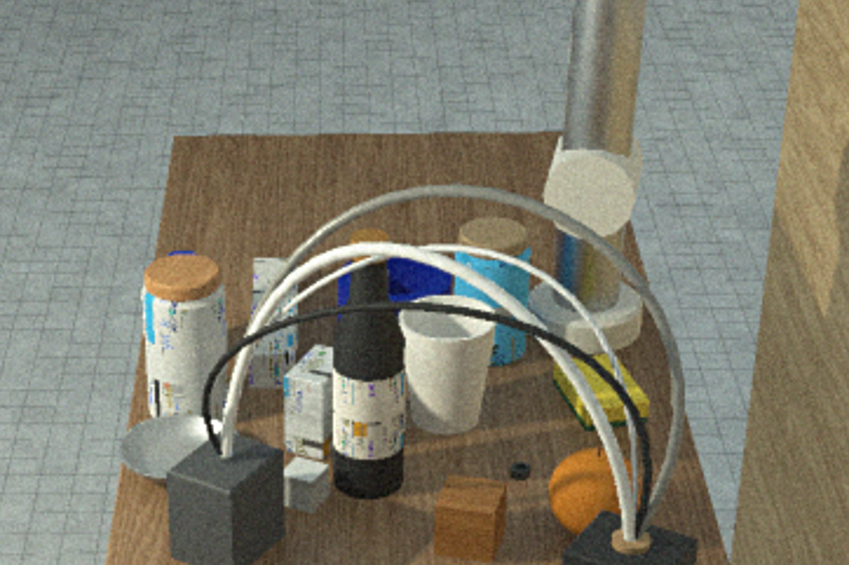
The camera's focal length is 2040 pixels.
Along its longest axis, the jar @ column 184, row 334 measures 0.5 feet.
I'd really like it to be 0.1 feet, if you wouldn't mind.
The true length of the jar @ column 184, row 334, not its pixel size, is 0.5 feet.
